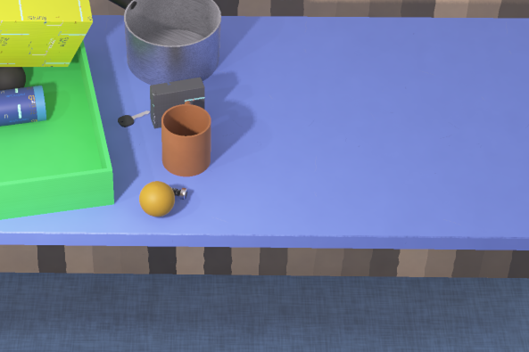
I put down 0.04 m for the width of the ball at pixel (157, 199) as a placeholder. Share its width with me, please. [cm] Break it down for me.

Distance from the camera: about 227.9 cm
Endpoints: (139, 198), (174, 198)
Apparent size = 174 - 139 = 35 px
Focal length: about 1450 px
Actual size = distance from the camera * apparent size / focal length = 227.9 * 35 / 1450 = 5.5 cm
